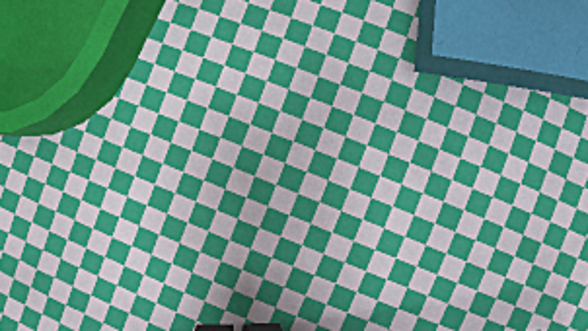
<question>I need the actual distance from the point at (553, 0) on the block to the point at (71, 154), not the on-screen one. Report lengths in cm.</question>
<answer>18.3</answer>
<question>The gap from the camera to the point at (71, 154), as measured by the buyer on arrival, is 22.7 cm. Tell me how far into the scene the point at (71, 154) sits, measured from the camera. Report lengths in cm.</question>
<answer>22.7</answer>
